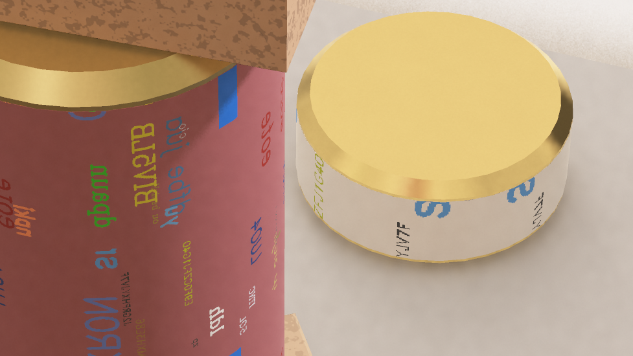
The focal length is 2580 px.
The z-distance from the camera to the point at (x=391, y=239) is 77.9 centimetres.
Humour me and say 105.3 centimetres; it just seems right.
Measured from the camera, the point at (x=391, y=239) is 77.9 centimetres away.
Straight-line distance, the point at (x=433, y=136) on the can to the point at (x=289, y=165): 6 centimetres.
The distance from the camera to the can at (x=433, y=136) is 77.8 centimetres.
